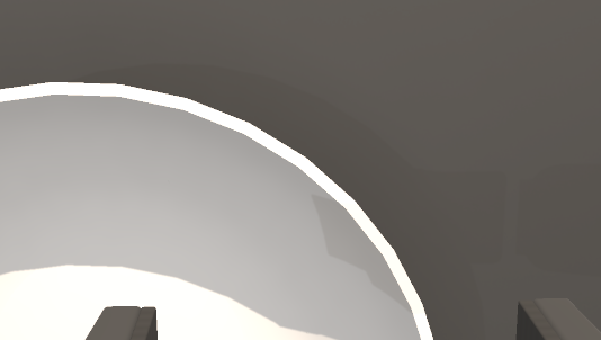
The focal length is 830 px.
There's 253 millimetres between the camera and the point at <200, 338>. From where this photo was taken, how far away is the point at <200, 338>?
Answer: The depth is 253 millimetres.
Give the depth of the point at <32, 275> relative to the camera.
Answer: Depth: 248 millimetres.
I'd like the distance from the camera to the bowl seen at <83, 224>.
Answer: That's 244 millimetres.
